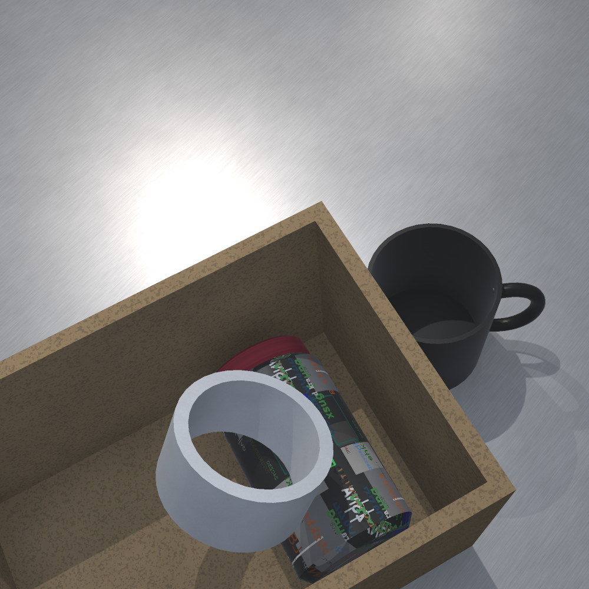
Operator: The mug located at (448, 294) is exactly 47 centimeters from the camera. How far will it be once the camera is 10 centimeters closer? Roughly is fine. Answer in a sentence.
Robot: That comes to 37 centimeters.
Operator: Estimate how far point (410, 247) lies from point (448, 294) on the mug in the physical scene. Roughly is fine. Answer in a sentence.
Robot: Measured point to point, point (448, 294) on the mug and point (410, 247) are 6 centimeters apart.
